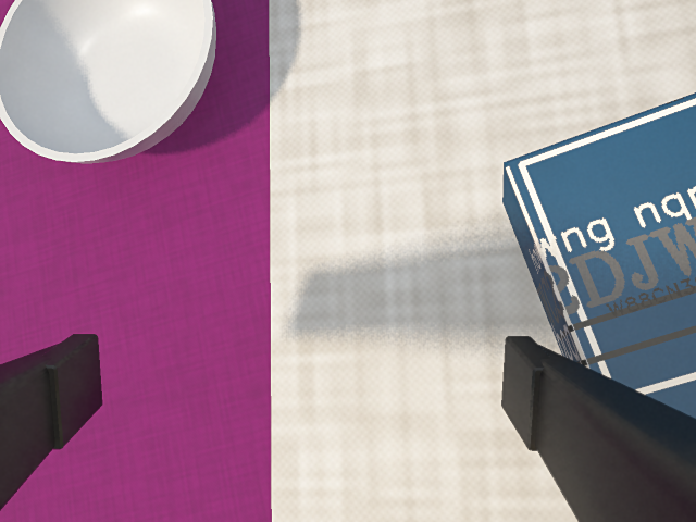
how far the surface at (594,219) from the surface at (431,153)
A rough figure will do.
3 in
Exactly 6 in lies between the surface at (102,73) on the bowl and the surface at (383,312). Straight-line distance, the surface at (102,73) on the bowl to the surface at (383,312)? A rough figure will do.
6 in
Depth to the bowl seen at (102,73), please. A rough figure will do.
10 in
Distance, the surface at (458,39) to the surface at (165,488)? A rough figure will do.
7 in
